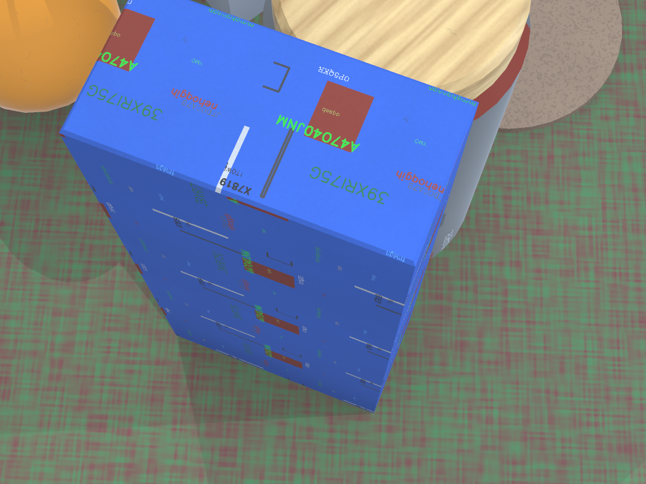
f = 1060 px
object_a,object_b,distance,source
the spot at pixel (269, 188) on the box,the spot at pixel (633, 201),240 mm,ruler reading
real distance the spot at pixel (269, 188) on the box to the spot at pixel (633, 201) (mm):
240
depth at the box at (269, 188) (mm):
218
